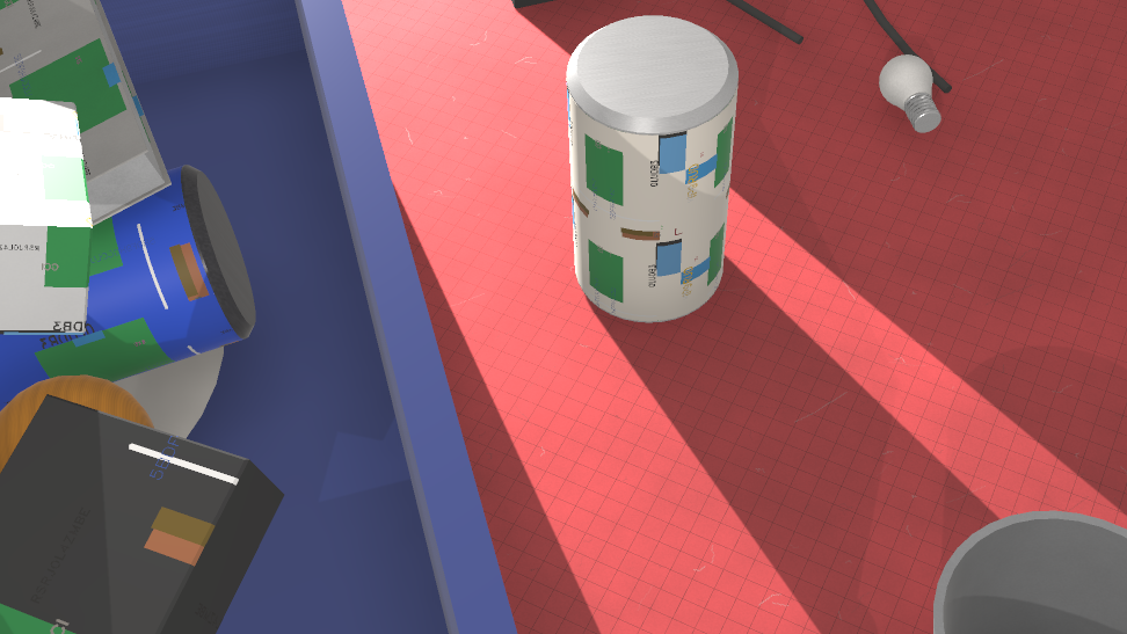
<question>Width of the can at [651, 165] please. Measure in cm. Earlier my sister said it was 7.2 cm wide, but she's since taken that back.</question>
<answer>6.3</answer>
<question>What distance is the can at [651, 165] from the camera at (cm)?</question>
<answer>53.7</answer>
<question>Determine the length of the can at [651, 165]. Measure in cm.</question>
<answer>13.1</answer>
